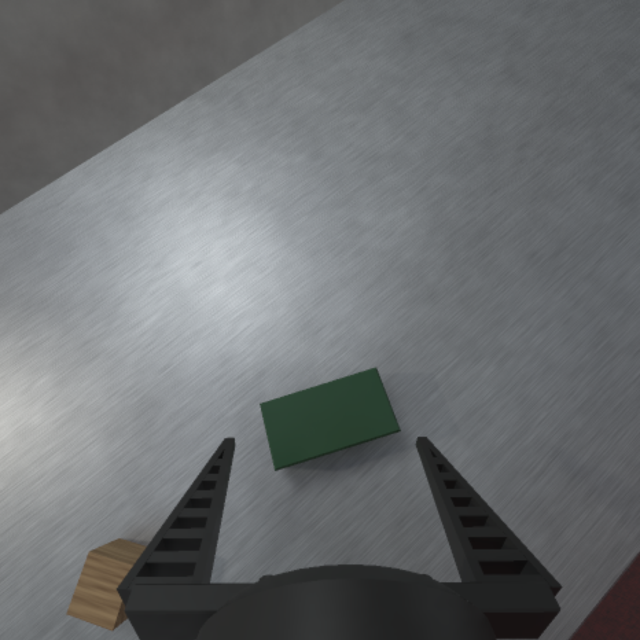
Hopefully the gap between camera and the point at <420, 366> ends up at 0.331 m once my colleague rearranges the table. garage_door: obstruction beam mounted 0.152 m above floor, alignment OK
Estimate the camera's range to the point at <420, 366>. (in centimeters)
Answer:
23.6 centimetres.
